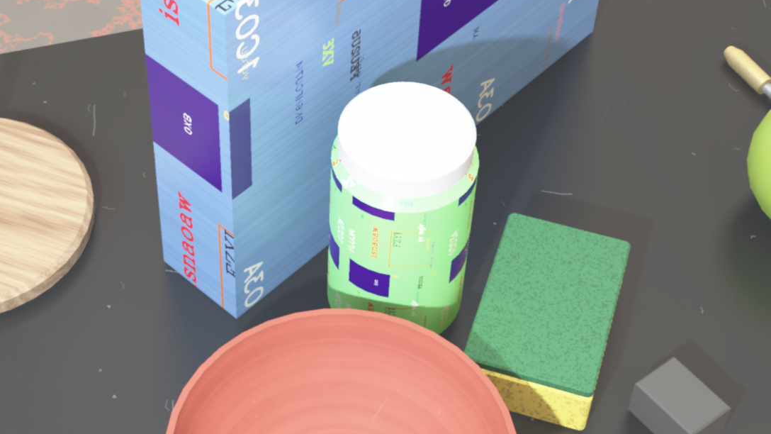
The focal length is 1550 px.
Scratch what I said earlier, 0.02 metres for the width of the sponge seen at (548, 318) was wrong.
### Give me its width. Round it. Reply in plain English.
My estimate is 0.06 metres.

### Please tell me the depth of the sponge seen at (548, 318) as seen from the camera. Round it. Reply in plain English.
The depth is 0.74 metres.

